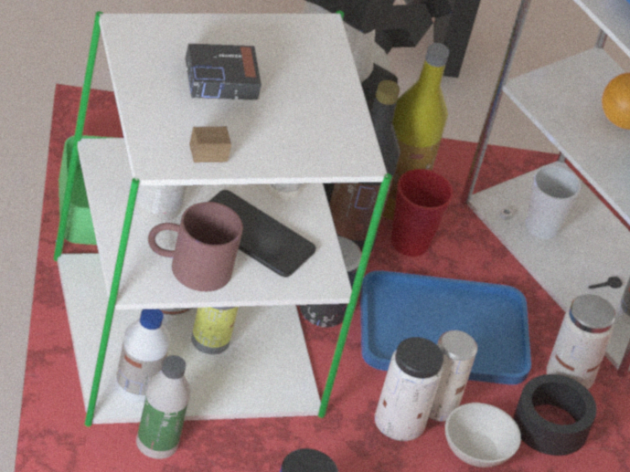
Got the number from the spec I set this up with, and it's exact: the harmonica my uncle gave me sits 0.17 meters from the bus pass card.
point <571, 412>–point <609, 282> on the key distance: 0.26 meters.
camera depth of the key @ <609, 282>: 4.4 meters.
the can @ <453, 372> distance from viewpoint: 4.1 meters.
